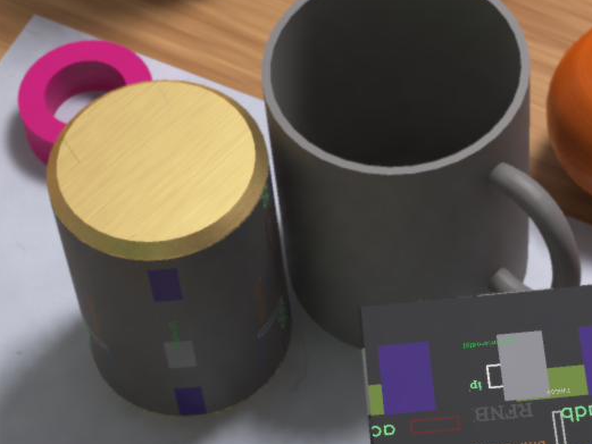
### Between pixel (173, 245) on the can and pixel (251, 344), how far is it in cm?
7.6 cm.

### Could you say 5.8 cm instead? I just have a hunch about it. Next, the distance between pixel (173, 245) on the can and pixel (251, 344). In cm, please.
7.6 cm.

